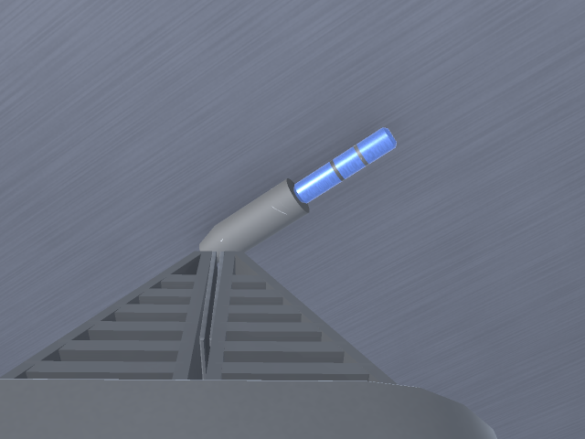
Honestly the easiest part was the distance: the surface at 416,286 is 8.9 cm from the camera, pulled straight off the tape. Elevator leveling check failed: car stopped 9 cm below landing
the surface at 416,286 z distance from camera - 8.9 cm.
